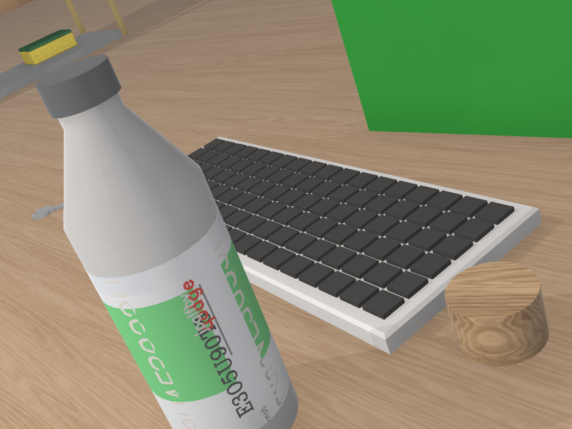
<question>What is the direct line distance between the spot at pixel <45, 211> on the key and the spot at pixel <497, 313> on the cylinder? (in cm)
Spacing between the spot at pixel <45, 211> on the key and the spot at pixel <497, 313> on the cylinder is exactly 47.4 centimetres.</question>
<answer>Straight line: 47.4 centimetres.</answer>
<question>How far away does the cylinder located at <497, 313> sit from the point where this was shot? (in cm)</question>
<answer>29.8 centimetres.</answer>
